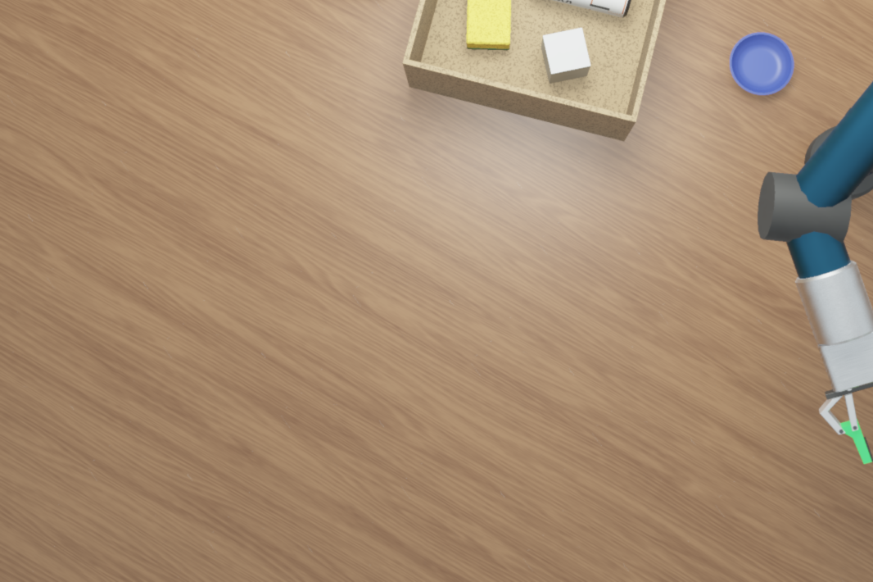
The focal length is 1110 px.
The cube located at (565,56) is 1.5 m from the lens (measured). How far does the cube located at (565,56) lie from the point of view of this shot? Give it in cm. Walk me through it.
Distance = 150.0 cm (given)
So the depth is 150.0 cm.
